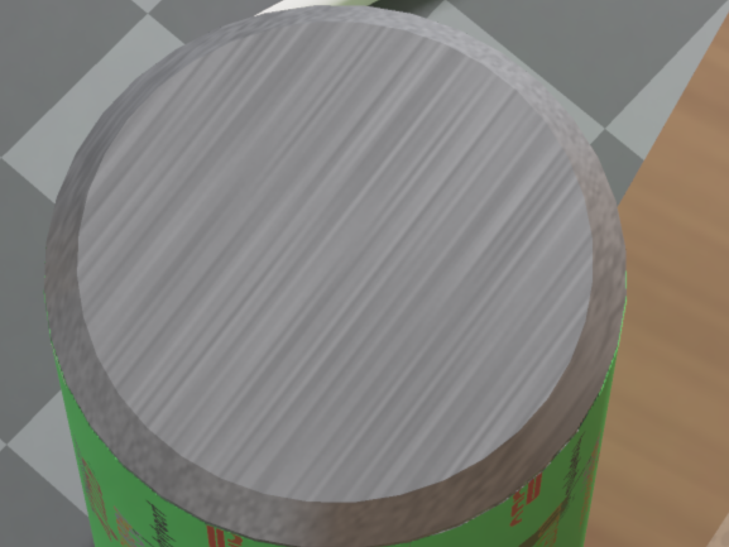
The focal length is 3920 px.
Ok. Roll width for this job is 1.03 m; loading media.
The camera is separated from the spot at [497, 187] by 0.44 m.
